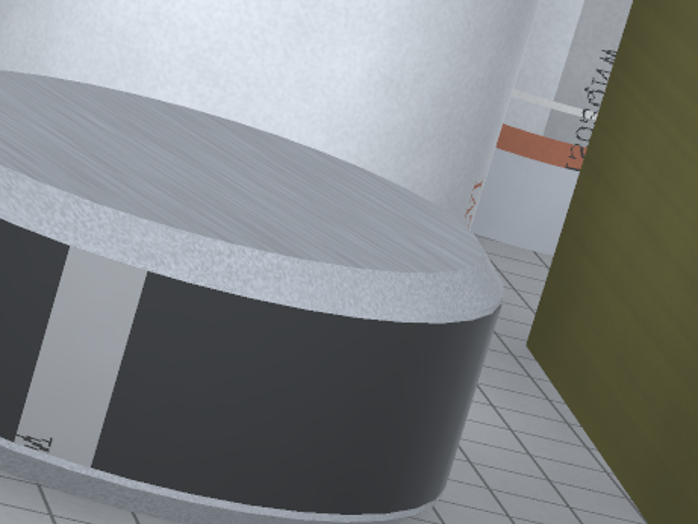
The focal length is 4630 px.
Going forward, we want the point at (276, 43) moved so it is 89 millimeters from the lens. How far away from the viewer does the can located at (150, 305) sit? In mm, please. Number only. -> 546
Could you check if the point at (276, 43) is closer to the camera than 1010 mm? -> yep
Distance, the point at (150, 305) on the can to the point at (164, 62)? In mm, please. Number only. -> 143
